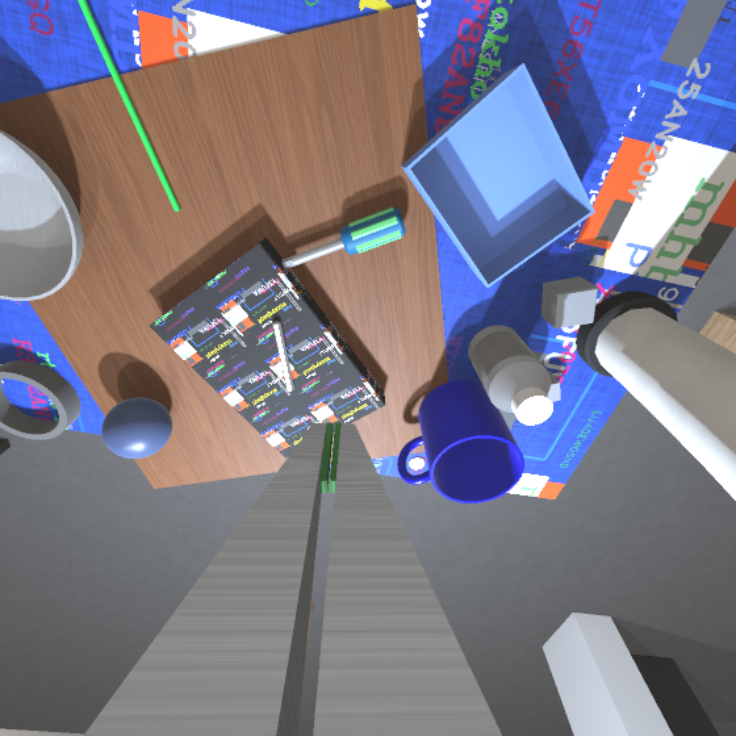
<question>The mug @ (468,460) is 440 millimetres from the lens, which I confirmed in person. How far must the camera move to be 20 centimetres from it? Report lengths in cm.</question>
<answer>24</answer>
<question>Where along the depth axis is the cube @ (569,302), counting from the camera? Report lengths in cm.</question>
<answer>34.7</answer>
